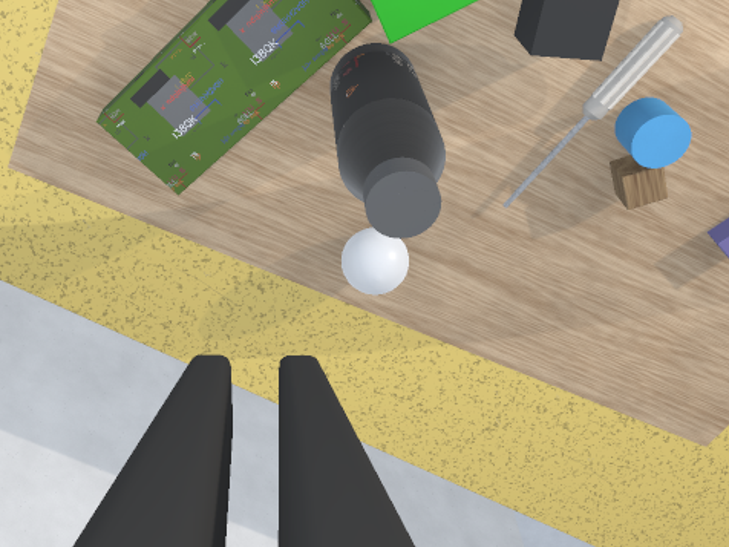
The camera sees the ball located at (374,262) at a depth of 45 centimeters.
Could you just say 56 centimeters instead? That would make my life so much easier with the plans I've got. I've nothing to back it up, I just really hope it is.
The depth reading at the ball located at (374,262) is 45 centimeters.
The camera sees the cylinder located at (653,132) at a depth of 44 centimeters.
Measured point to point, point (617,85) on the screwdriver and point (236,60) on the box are 20 centimeters apart.
